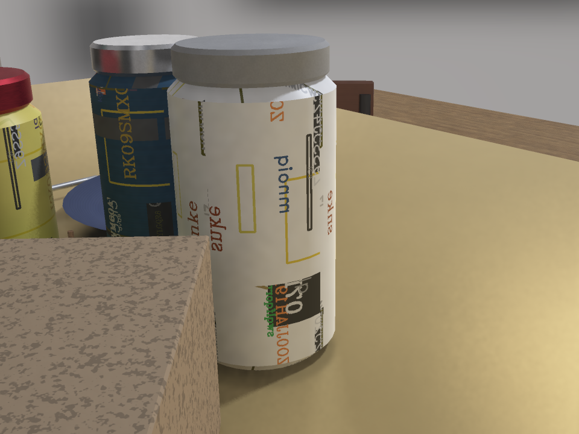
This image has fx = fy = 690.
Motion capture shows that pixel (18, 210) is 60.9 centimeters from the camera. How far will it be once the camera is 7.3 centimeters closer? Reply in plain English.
It works out to 53.6 centimeters.

